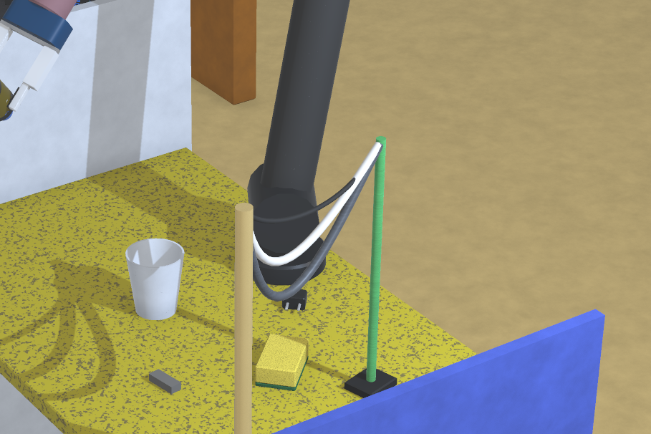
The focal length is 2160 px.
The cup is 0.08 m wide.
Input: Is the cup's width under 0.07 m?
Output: no
